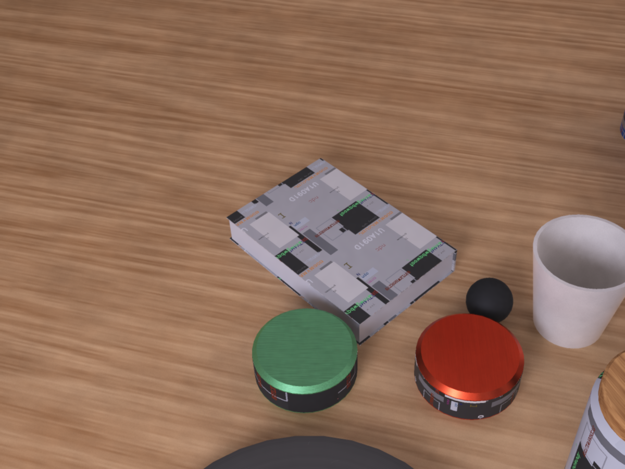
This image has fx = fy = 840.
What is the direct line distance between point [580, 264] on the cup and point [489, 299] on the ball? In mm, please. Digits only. 89
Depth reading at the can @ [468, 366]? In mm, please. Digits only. 651
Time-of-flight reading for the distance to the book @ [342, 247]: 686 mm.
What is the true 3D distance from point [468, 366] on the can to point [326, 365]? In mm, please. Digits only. 101
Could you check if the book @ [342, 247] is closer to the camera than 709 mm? Yep.
